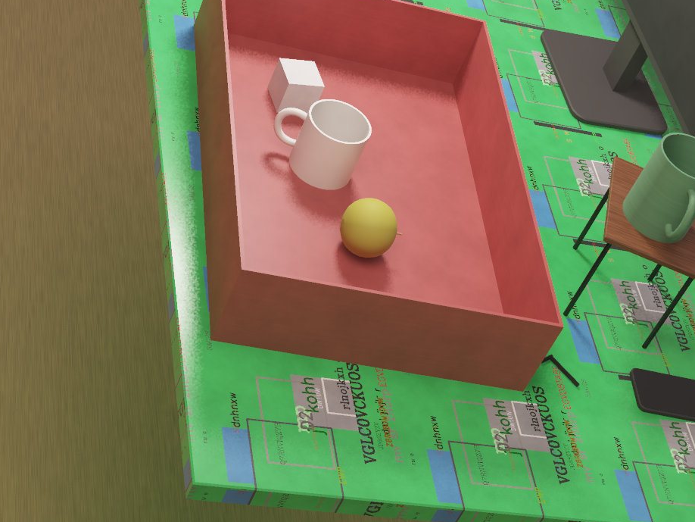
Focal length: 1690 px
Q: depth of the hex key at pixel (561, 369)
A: 2.13 meters
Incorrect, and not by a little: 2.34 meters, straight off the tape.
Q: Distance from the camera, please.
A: 2.34 meters
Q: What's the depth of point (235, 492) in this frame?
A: 2.01 meters
